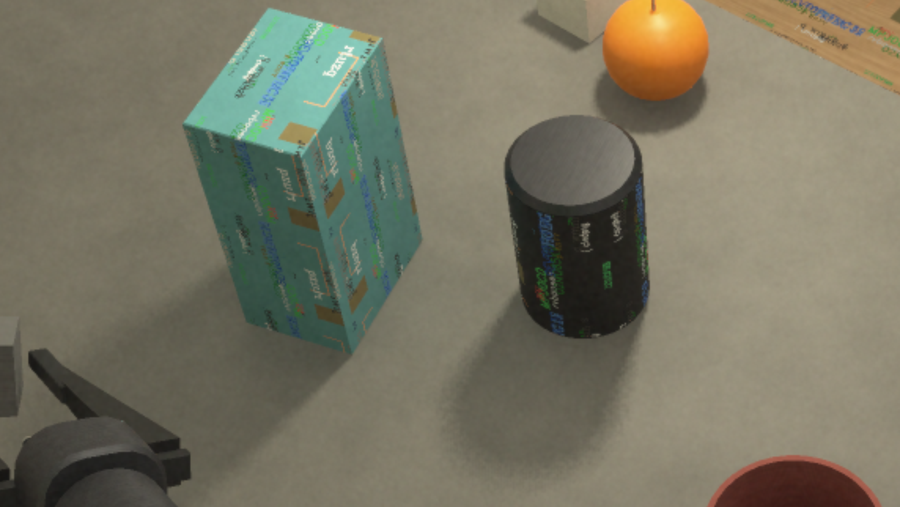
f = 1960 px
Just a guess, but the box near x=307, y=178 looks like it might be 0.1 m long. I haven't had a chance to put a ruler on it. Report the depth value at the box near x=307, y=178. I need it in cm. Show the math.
True size ≈ 18.9 cm
Endpoints: (268, 8), (335, 348)
Size in the image = sqrt((335 - 268)^2 + (348 - 8)^2) = 347 px
Distance from the camera = focal length * true size / size in the image = 1960 * 18.9 / 347 = 106.8 cm
